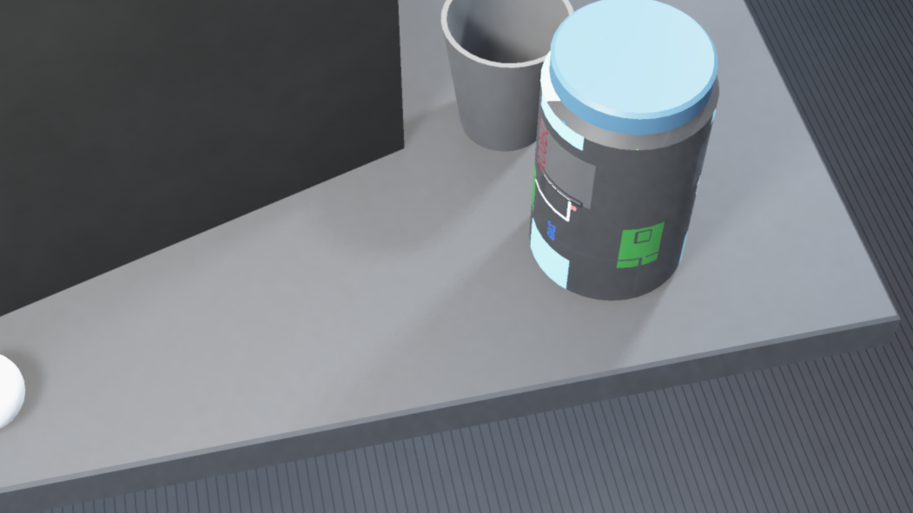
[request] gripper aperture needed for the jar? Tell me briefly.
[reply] For the jar, the width is 83 mm.
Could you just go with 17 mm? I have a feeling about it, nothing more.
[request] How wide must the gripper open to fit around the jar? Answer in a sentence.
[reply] The physical width of the jar comes out to 83 mm.
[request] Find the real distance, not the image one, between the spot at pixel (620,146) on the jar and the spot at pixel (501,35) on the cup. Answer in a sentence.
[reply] The 3D distance between the spot at pixel (620,146) on the jar and the spot at pixel (501,35) on the cup comes to 192 mm.
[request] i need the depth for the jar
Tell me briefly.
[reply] Measured from the camera, the jar is 634 mm away.
